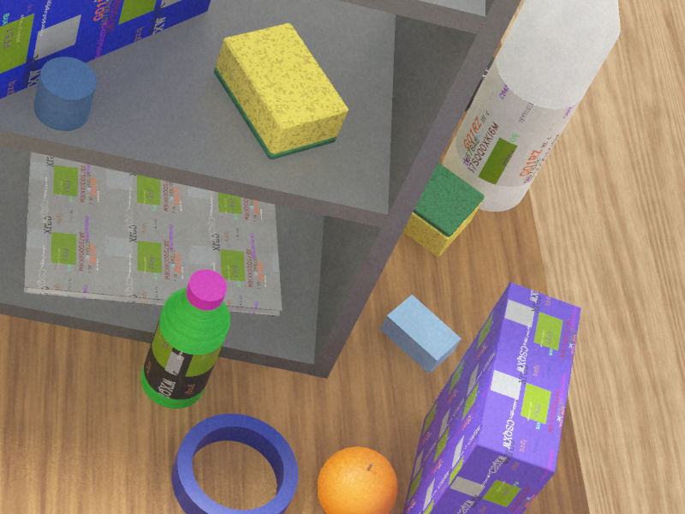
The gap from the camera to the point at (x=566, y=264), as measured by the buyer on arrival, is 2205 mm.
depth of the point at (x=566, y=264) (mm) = 2205
